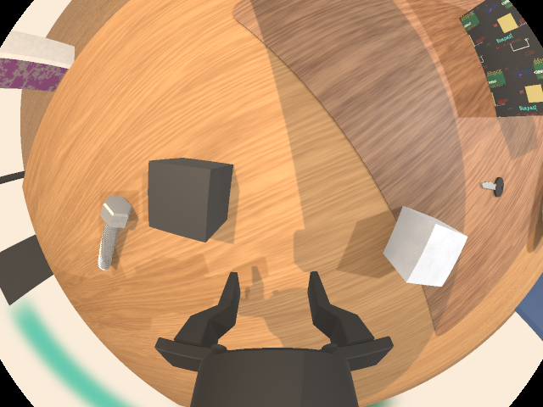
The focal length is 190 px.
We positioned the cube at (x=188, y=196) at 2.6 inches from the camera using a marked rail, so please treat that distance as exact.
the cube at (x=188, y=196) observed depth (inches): 2.6
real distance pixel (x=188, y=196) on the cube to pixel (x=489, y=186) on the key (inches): 7.1
